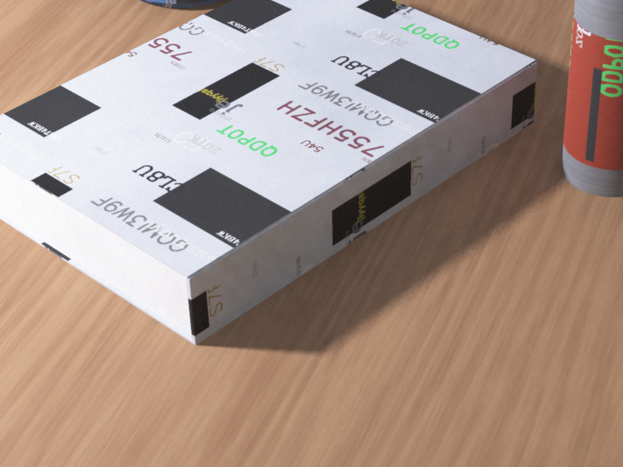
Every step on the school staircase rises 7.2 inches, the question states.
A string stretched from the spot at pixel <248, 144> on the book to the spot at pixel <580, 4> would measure 6.2 inches.
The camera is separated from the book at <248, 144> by 27.3 inches.
